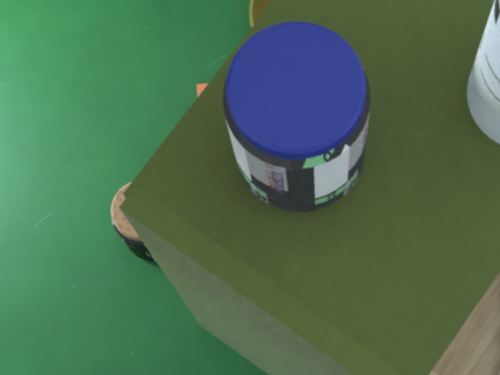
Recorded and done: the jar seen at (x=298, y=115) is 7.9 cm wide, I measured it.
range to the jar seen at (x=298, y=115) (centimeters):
65
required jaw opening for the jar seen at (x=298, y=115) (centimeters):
7.9
